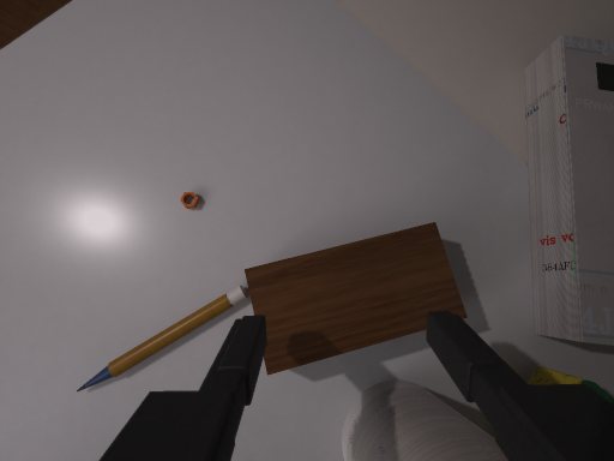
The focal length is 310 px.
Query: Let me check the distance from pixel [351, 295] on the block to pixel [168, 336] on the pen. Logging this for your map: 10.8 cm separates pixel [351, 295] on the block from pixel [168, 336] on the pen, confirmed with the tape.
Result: 10.8 cm.
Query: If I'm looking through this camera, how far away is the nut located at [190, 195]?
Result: 20.1 cm.
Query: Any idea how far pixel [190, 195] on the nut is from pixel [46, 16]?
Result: 139.9 cm.
